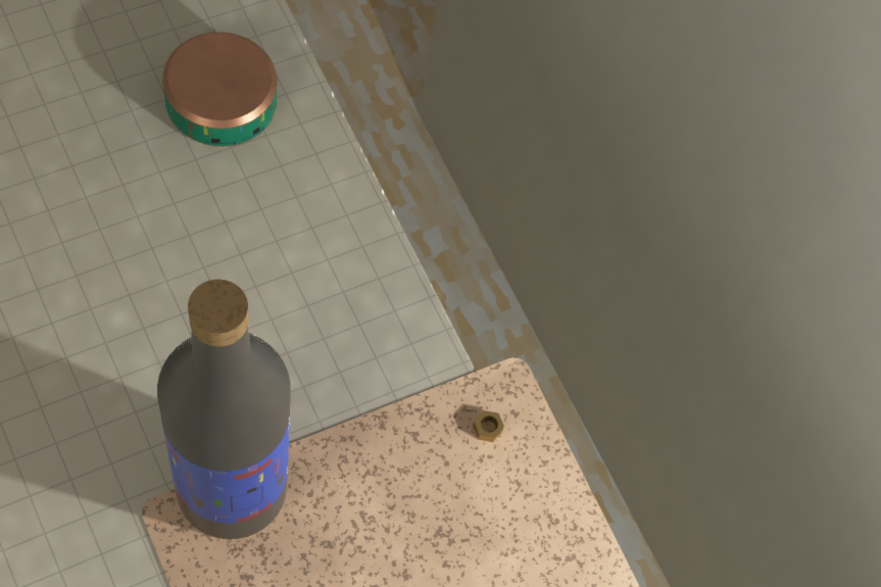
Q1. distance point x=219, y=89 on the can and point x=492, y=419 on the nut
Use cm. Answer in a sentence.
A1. A straight line from point x=219, y=89 on the can to point x=492, y=419 on the nut would be 32.2 centimeters long.

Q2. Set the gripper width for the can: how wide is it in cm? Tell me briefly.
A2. The width of the can is 8.3 centimeters.

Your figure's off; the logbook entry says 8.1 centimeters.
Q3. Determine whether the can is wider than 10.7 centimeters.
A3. no

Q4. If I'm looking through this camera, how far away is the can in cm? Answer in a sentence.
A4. The z-distance from the camera to the can is 106.3 centimeters.

